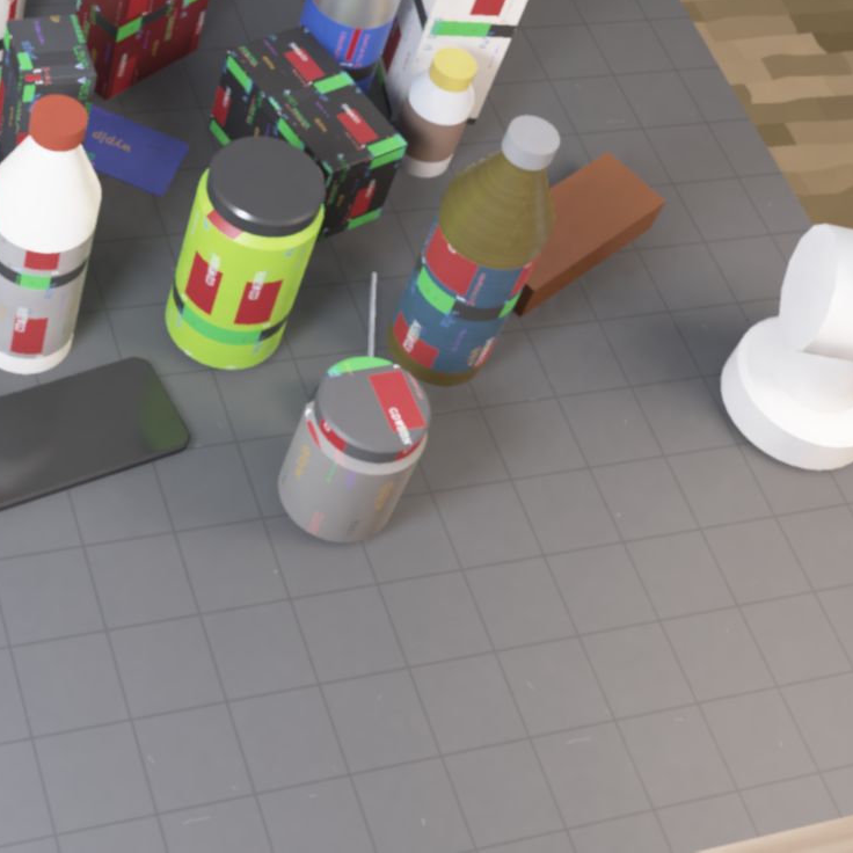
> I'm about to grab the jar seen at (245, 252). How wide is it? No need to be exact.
Around 3 inches.
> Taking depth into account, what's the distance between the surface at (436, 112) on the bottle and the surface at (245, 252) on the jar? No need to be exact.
Around 10 inches.
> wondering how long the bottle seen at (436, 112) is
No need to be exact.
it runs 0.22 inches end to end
It looks closer to 4 inches, so I'd double-check that 0.22 inches.
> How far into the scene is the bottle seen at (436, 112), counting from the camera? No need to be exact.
Around 48 inches.
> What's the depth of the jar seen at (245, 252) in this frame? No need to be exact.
Around 41 inches.
